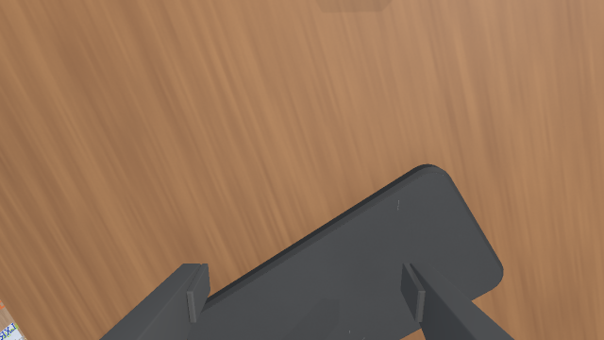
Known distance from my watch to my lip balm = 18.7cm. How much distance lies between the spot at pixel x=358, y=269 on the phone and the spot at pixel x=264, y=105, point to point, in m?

0.083 m.

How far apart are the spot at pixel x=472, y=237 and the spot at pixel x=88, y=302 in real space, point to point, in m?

0.184 m.

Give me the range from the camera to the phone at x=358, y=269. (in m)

0.142 m.

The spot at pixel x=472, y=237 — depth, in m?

0.138 m.

